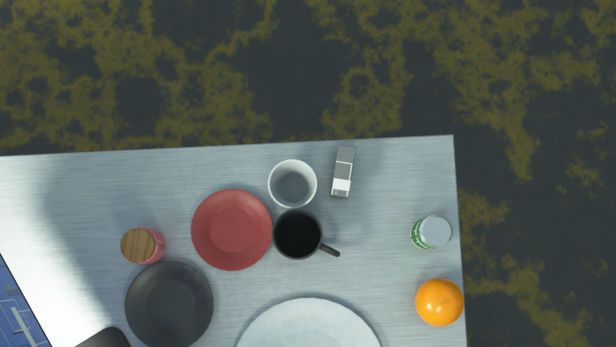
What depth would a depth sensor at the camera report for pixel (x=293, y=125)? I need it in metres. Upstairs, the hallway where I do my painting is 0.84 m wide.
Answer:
approximately 2.12 m
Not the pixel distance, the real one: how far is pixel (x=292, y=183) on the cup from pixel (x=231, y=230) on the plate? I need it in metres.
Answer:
approximately 0.13 m
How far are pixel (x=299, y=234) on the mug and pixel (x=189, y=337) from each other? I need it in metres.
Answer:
approximately 0.25 m
